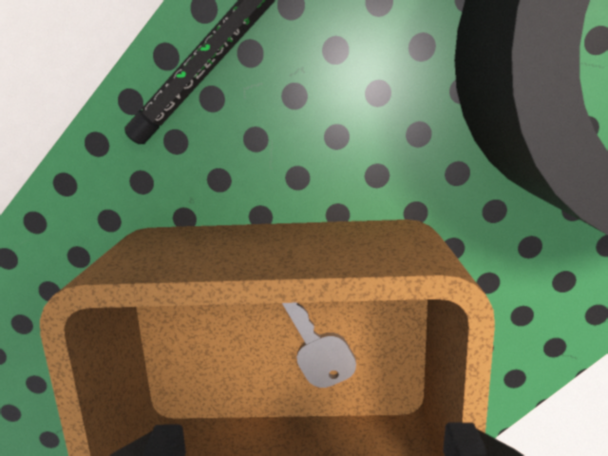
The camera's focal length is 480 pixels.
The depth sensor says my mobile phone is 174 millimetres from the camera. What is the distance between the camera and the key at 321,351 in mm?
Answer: 181 millimetres.
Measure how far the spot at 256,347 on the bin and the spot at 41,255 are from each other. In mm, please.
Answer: 88 millimetres.
